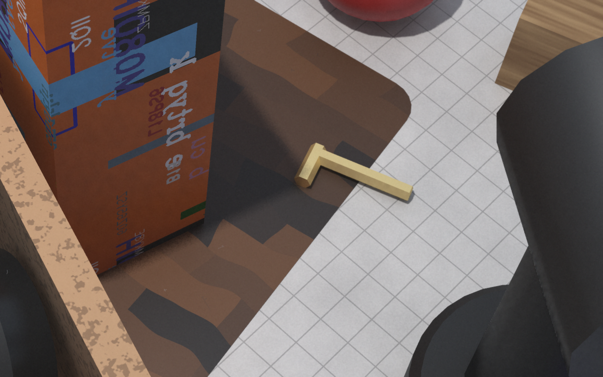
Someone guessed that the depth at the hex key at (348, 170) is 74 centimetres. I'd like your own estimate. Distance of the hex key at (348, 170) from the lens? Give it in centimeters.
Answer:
58.8 cm
